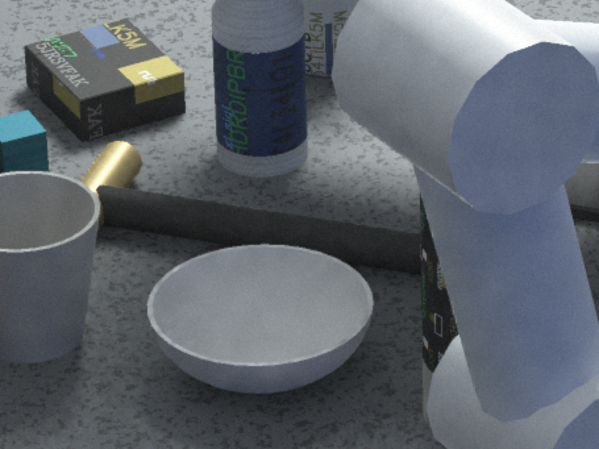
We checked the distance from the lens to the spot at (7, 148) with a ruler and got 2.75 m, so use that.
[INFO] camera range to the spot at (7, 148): 2.75 m
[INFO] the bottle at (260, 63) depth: 2.72 m
